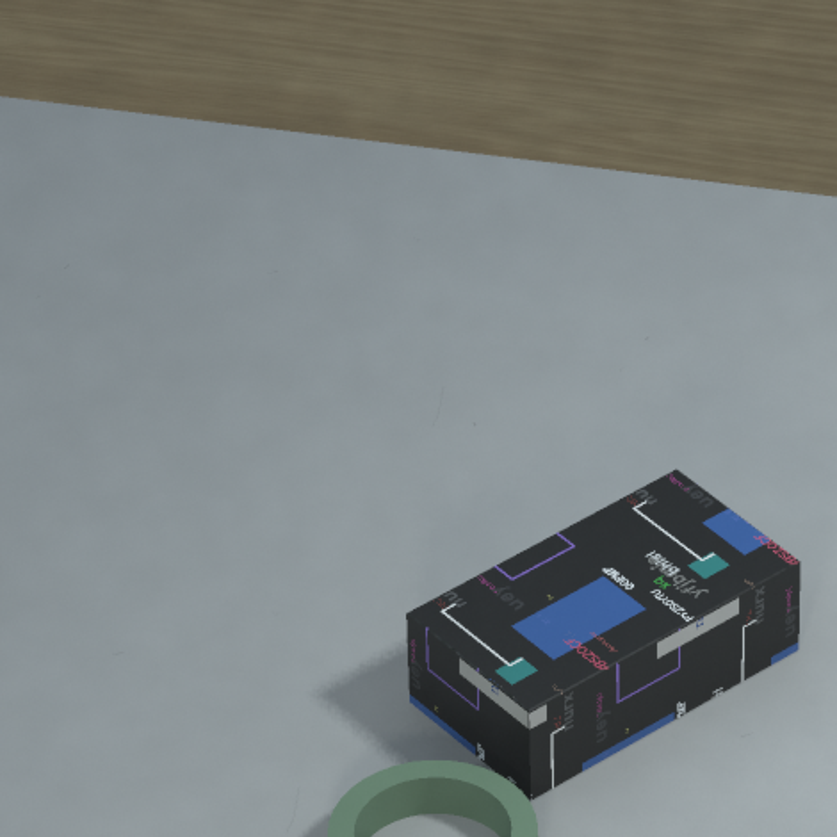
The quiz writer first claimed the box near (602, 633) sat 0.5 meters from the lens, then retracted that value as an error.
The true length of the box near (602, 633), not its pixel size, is 0.19 meters.
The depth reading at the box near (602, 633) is 2.86 meters.
